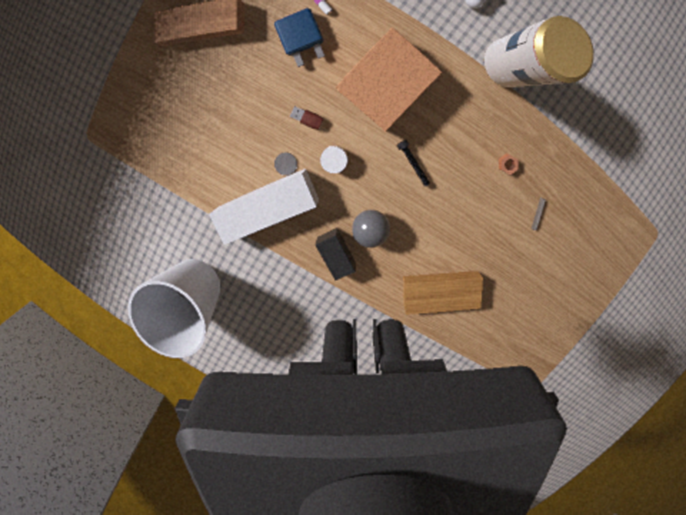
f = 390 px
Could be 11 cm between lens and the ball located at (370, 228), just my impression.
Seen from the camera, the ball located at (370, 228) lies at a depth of 38.4 cm.
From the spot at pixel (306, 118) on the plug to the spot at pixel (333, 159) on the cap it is 5.1 cm.
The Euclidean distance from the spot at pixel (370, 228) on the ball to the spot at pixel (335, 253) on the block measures 4.9 cm.
